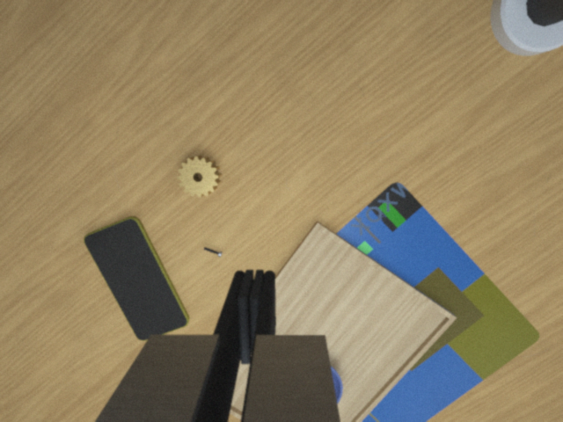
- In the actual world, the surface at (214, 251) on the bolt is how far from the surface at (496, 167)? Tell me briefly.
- My estimate is 353 mm.
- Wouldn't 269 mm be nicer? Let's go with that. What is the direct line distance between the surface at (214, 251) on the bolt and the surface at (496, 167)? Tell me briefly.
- About 353 mm, straight-line.
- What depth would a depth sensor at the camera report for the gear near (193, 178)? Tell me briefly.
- 382 mm, roughly.
